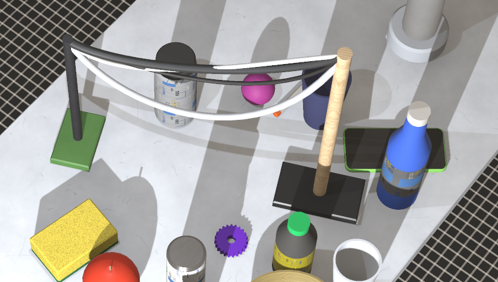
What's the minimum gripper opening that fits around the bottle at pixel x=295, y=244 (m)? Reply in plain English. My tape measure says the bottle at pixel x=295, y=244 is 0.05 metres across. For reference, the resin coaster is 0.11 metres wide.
In reality, the bottle at pixel x=295, y=244 is 0.05 m wide.
